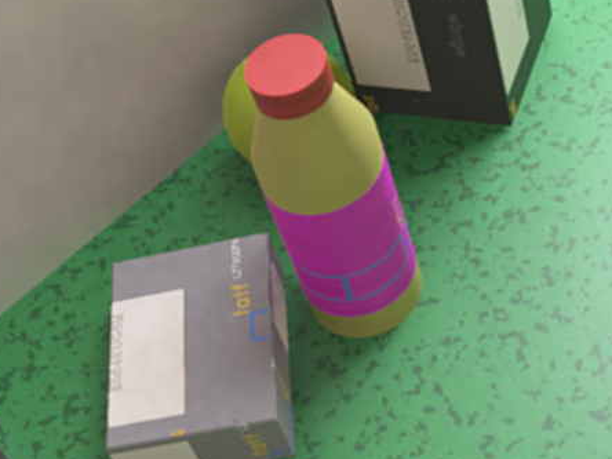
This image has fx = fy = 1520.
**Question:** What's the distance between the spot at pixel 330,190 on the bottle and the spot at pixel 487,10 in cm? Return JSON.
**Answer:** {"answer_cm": 12.1}

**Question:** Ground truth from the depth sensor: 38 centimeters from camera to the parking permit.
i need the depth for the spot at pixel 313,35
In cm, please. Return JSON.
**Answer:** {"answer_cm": 73.4}

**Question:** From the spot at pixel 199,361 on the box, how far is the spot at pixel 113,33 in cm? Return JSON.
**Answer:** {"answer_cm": 14.8}

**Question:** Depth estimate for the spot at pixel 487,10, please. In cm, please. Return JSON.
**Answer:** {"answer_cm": 62.6}

